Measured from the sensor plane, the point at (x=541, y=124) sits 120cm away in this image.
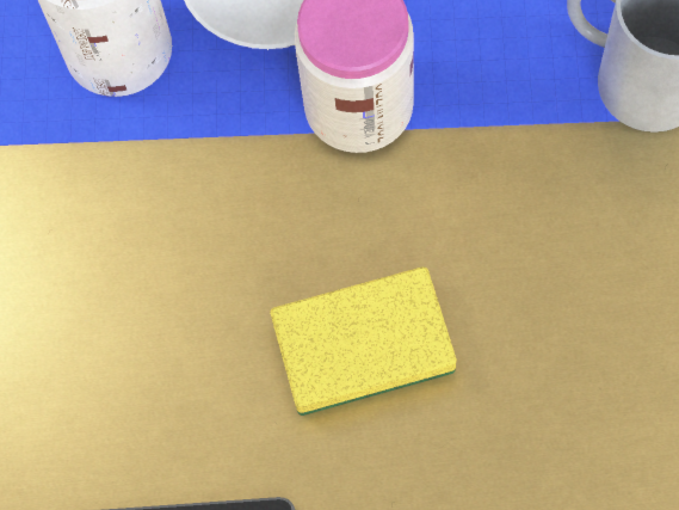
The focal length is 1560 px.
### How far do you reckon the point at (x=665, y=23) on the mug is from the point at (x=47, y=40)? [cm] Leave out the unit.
48

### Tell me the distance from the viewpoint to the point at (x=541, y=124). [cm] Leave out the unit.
120

